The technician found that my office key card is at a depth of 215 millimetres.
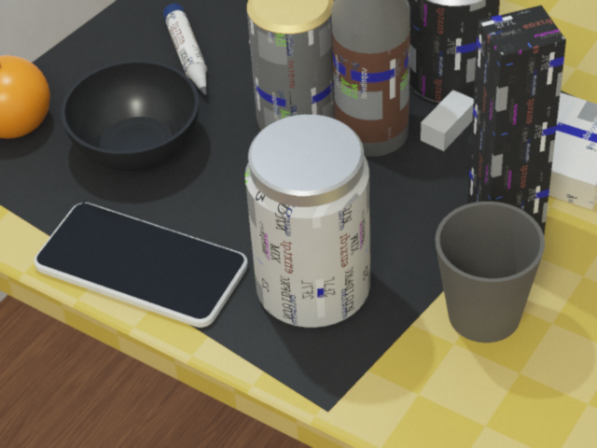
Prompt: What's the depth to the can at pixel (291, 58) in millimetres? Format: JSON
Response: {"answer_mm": 1133}

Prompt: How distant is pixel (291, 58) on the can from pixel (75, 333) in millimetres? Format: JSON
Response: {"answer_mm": 843}

